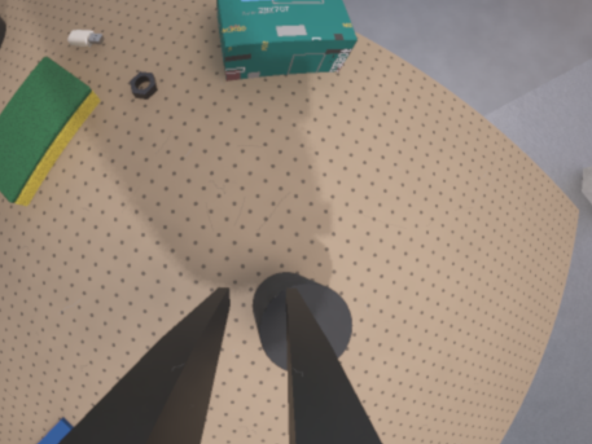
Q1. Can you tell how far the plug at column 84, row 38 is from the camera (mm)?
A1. 191 millimeters

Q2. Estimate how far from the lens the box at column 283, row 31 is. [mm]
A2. 184 millimeters

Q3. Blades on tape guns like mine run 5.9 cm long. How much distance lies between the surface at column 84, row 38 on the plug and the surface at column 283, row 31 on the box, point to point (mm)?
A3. 172 millimeters

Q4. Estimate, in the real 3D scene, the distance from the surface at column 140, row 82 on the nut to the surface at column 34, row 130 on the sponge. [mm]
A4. 92 millimeters

